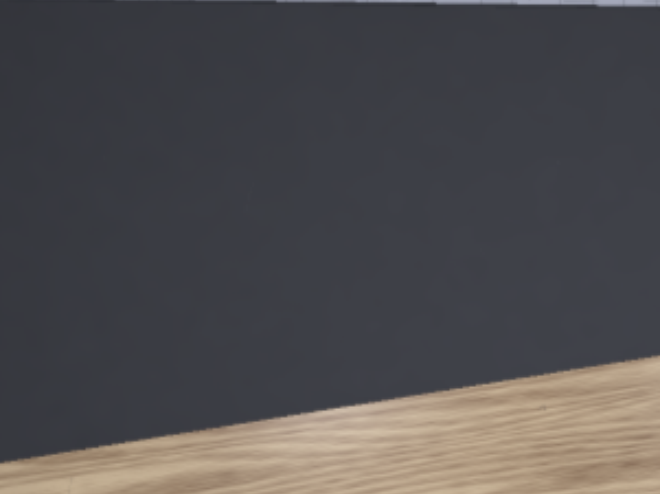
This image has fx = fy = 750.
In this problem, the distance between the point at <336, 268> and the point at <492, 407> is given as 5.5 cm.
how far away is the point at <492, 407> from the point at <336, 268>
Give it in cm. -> 5.5 cm
